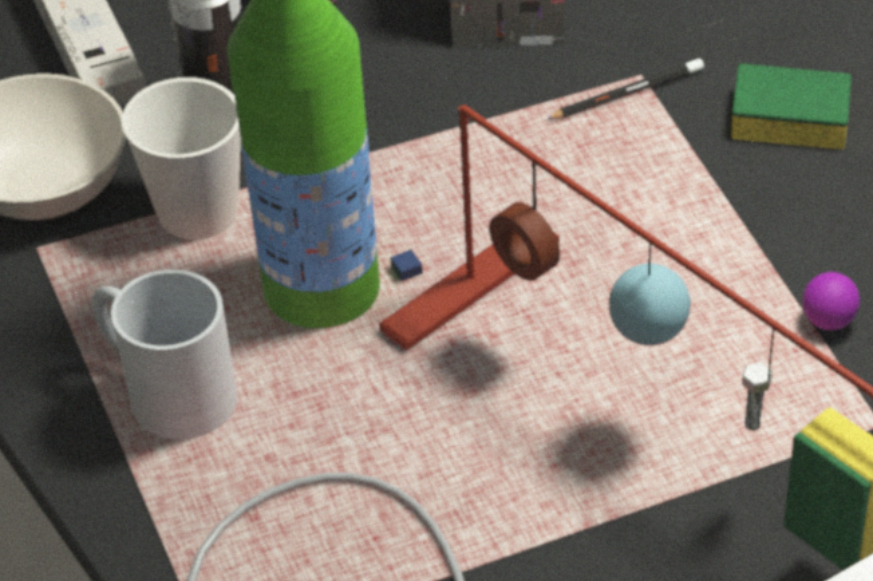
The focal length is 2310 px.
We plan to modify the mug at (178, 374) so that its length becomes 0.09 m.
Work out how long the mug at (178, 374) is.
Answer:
0.12 m
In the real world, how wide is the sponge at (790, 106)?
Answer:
0.09 m
